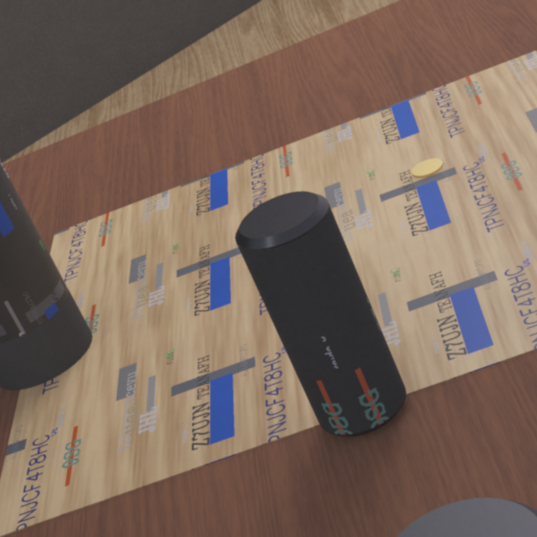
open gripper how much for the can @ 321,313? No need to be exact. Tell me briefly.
0.05 m or so.
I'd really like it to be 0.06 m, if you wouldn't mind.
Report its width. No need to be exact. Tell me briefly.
0.05 m, roughly.
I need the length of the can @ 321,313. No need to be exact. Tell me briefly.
I'd put the can @ 321,313 at 0.14 m.
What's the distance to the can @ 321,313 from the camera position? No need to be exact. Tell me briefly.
Its depth is about 0.74 m.
